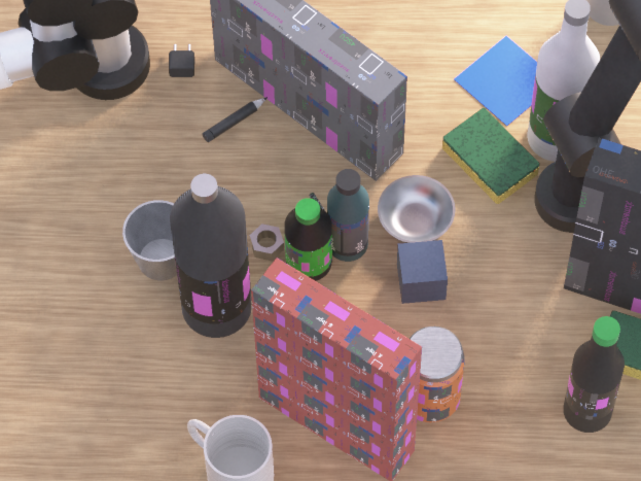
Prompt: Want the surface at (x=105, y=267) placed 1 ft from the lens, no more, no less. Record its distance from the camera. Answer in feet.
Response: Approximately 9.7 ft

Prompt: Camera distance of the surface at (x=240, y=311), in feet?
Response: Approximately 9.4 ft

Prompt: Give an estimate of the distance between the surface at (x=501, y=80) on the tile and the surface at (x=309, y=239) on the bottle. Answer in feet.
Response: Approximately 1.3 ft

